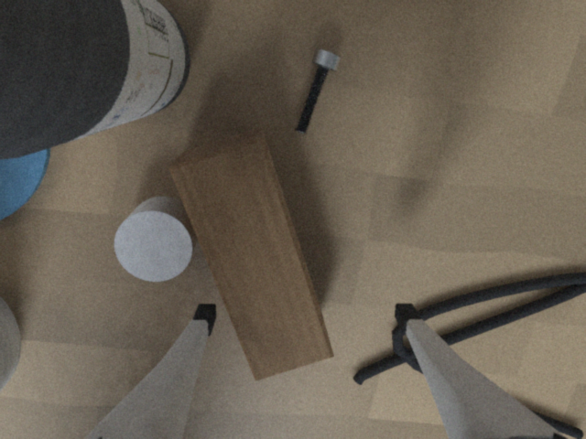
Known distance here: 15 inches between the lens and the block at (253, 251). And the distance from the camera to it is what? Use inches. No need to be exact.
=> 15
